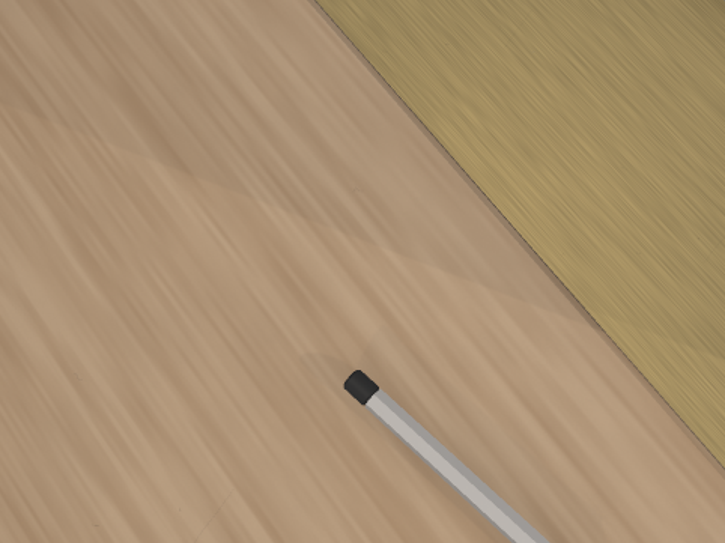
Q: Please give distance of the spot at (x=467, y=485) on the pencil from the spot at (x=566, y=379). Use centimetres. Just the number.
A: 5
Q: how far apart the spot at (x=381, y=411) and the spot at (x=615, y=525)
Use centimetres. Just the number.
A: 8.7
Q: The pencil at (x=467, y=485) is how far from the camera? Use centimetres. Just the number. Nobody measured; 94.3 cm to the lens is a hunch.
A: 29.2
